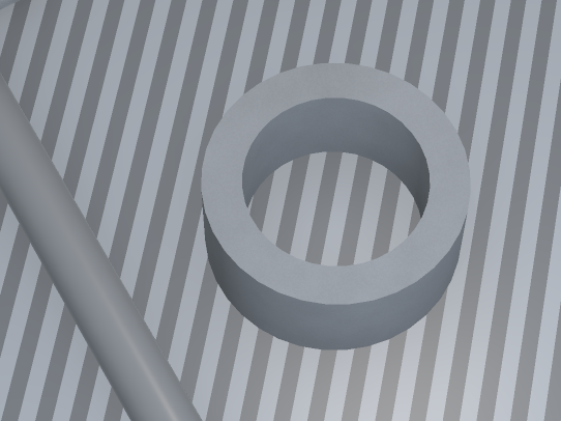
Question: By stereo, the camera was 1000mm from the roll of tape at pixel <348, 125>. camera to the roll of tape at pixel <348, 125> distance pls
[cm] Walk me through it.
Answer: Distance from the camera = 100.0 cm (from the question)
Answer: 100.0 cm
